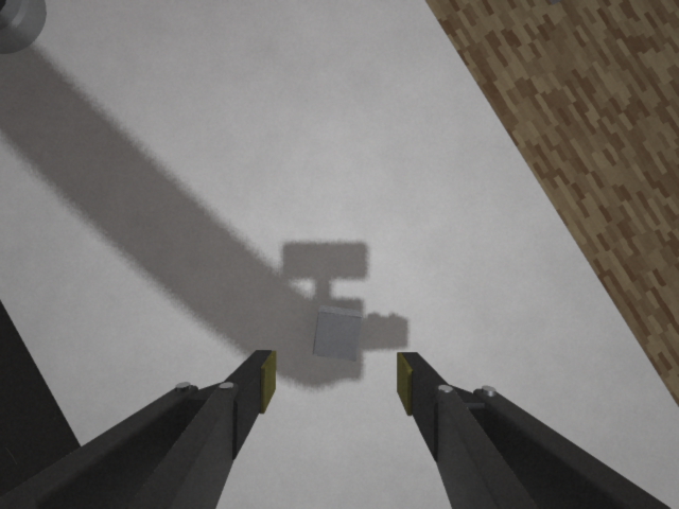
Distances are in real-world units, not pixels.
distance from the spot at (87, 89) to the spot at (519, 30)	54.7 inches
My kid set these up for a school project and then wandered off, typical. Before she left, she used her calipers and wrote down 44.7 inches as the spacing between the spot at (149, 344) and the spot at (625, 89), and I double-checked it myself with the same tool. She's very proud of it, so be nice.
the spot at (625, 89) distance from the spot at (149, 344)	44.7 inches
